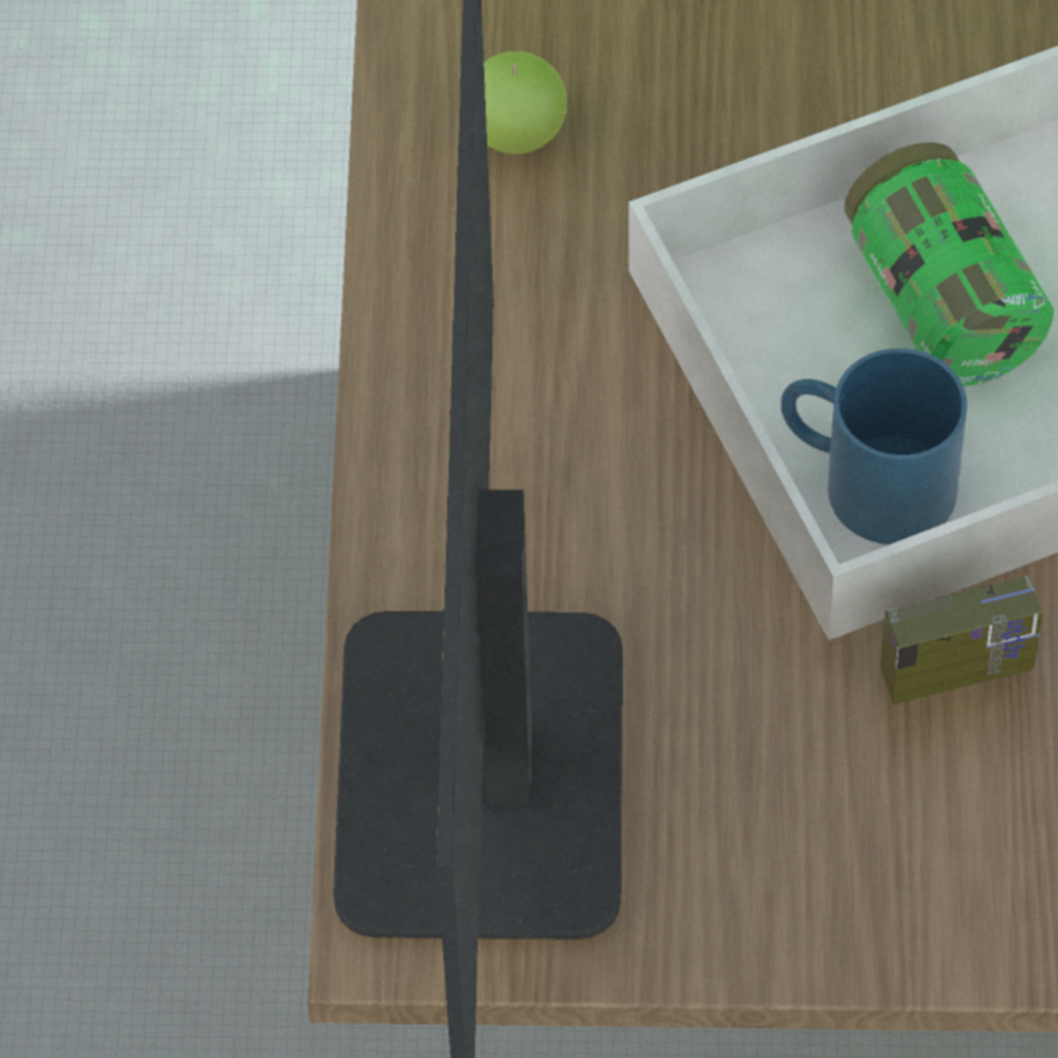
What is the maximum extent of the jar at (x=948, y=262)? 16 cm
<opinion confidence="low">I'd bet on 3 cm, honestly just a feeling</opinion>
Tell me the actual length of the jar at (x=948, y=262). 16 cm
